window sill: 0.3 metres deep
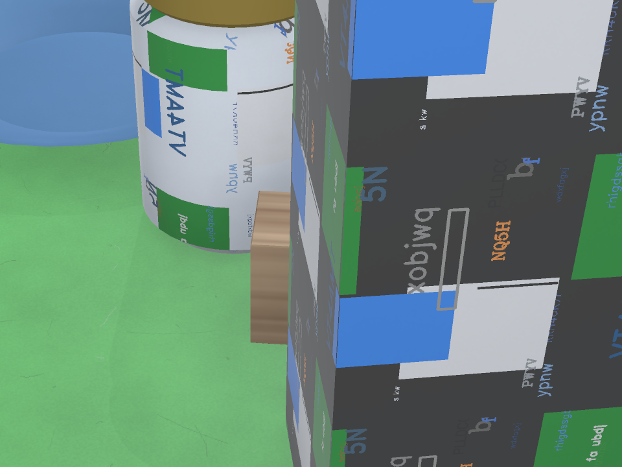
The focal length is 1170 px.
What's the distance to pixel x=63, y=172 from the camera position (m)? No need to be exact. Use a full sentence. In camera coordinates, pixel x=63, y=172 has a depth of 0.45 metres.
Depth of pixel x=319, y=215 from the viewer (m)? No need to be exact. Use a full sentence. The depth at pixel x=319, y=215 is 0.25 metres.
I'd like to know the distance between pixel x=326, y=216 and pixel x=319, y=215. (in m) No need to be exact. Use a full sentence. The Euclidean distance from pixel x=326, y=216 to pixel x=319, y=215 measures 0.01 metres.
